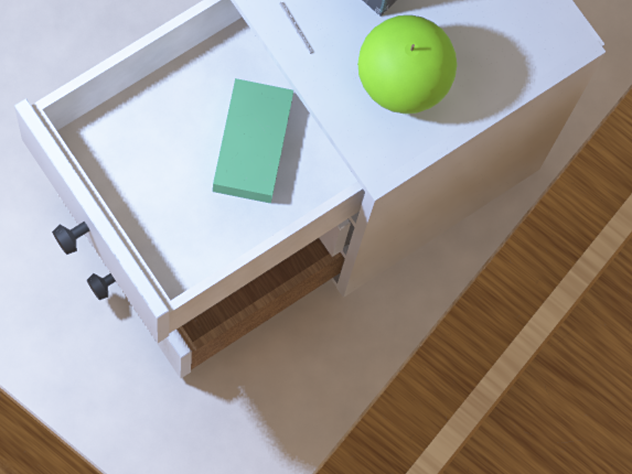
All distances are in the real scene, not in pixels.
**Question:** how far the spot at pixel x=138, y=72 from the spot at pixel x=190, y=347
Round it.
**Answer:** 0.3 meters

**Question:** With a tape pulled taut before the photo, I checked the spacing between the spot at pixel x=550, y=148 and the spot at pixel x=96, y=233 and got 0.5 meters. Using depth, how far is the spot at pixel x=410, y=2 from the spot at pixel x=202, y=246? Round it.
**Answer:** 0.3 meters

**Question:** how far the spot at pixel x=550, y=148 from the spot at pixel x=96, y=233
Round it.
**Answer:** 0.5 meters

